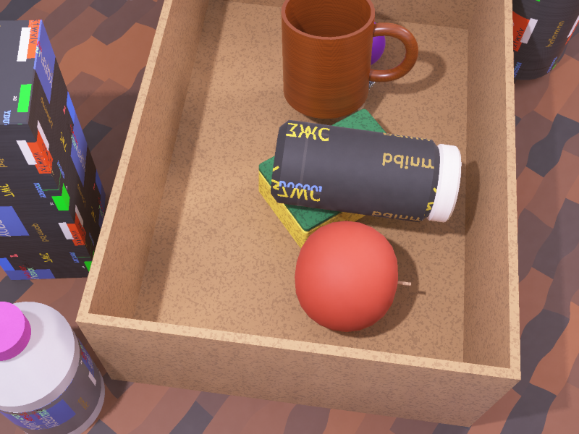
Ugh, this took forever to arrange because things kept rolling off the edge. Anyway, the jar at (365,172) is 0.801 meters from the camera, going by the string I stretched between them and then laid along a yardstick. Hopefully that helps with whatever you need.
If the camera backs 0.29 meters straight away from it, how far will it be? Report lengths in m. 1.091 meters
